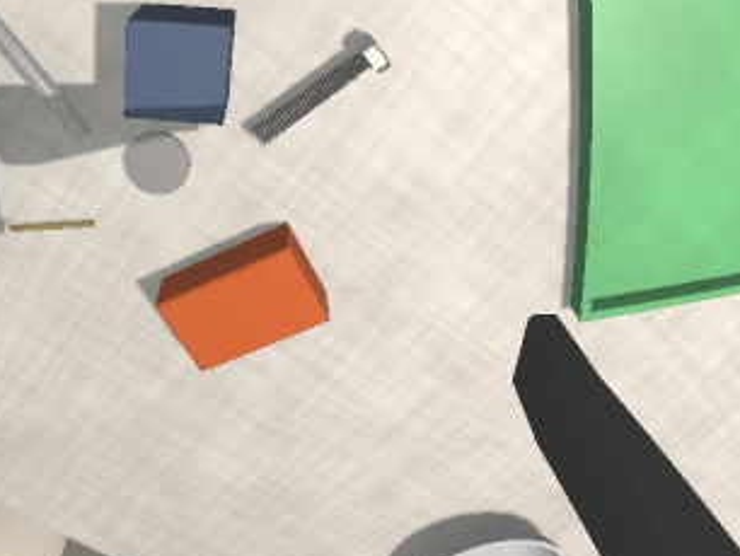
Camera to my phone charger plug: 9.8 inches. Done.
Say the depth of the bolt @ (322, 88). 9.1 inches
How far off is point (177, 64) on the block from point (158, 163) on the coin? 2.1 inches
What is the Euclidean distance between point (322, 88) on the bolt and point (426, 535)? 9.6 inches
